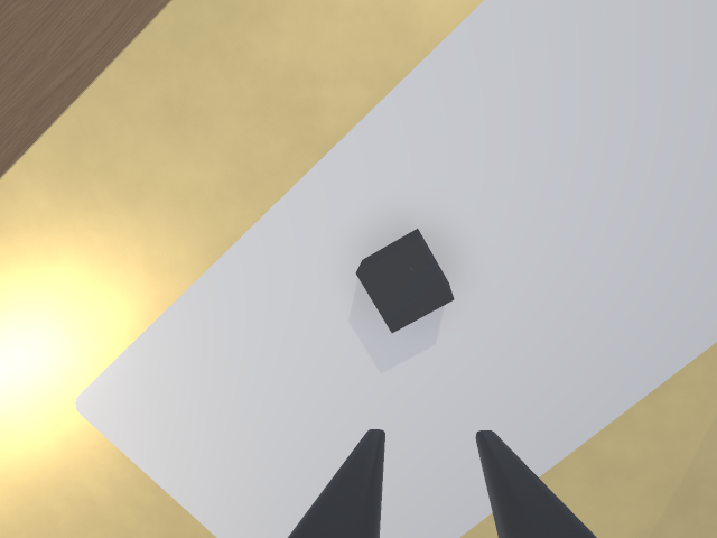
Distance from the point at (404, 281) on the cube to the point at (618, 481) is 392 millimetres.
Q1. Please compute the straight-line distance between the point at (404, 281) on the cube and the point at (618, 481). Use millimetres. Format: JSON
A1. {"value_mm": 392}

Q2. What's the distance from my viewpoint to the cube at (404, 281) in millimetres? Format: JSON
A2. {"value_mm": 513}

